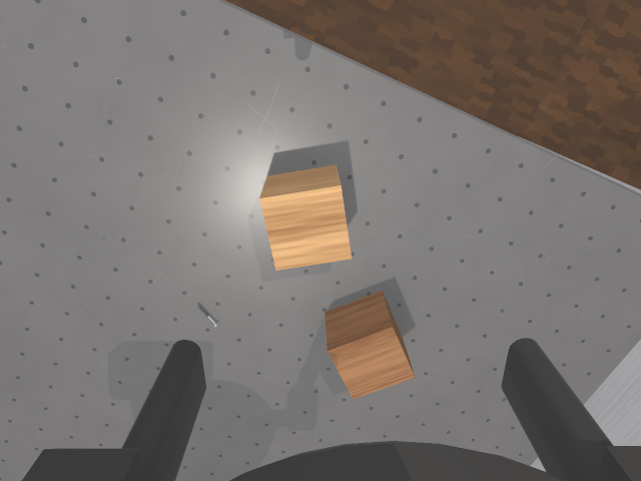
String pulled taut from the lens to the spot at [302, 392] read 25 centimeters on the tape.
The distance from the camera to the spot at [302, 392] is 25 centimeters.
